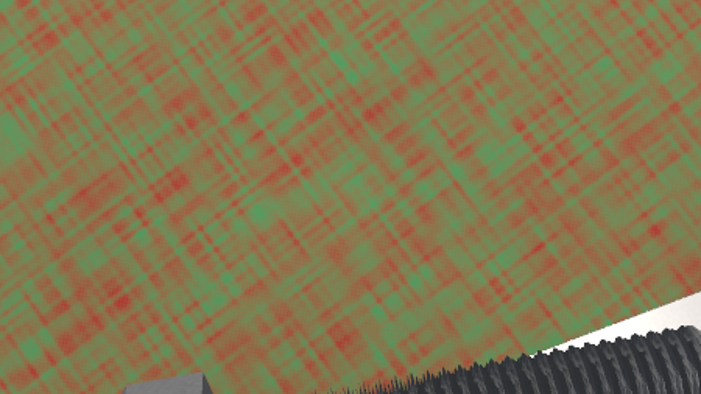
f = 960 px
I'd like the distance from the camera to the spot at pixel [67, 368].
18.5cm

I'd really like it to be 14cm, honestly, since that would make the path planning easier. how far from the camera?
18.5cm

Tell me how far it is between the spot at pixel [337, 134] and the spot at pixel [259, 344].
4.4cm

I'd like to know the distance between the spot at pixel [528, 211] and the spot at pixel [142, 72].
8.1cm

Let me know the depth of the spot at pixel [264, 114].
19cm

